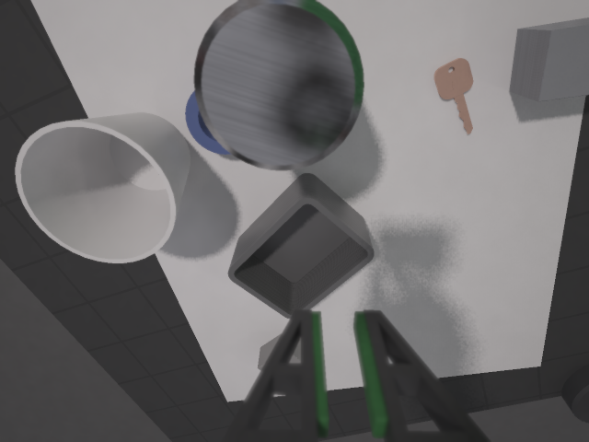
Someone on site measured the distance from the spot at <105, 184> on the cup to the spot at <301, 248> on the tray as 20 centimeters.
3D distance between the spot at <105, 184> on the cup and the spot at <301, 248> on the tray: 20 centimeters
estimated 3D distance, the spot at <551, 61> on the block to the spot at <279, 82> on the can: 21.4 centimeters
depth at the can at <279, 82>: 16.7 centimeters
